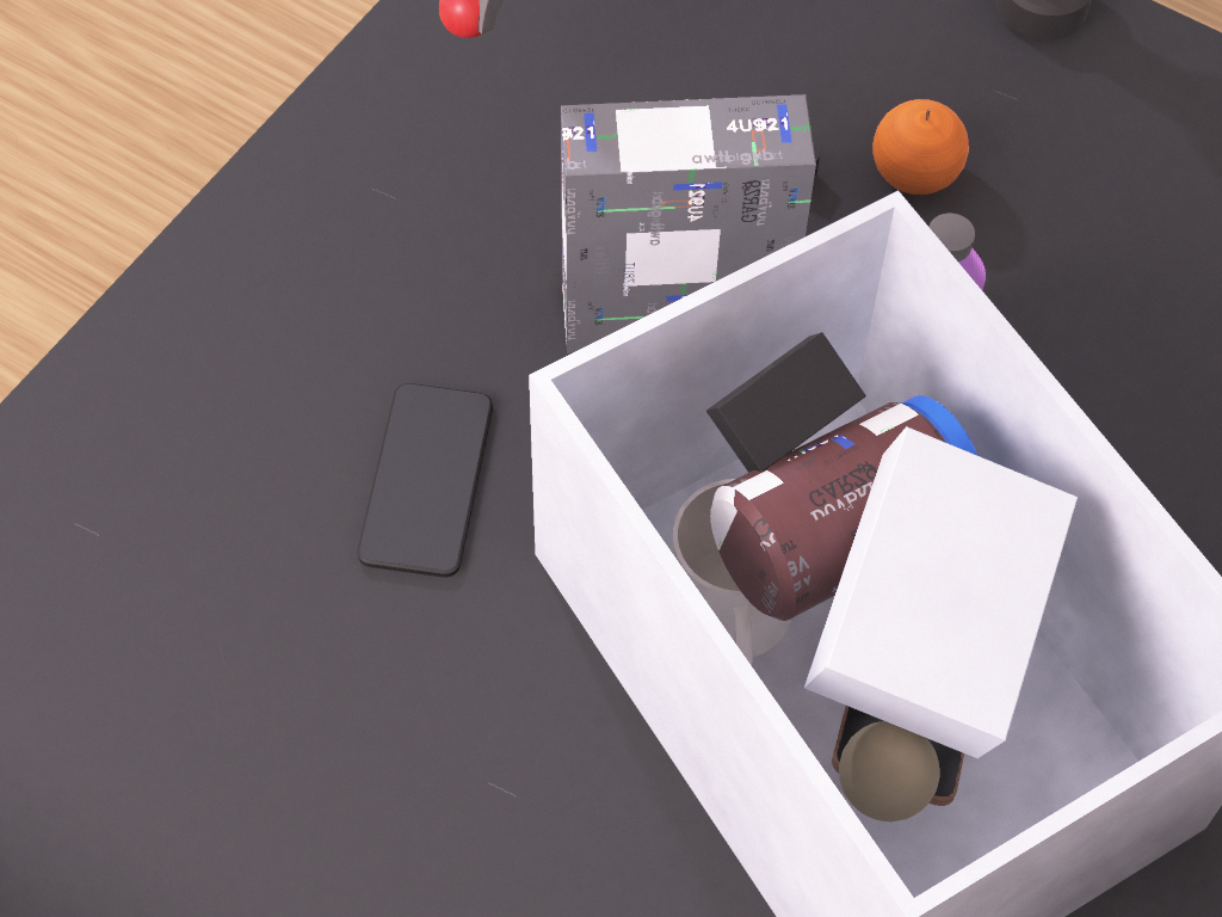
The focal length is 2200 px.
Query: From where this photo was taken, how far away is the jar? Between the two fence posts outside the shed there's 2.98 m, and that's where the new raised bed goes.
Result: Close to 1.27 m.
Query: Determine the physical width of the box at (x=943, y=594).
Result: Approximately 0.11 m.
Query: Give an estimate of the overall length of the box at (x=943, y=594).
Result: around 0.16 m
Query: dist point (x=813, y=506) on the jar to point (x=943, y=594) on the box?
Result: About 0.1 m, straight-line.
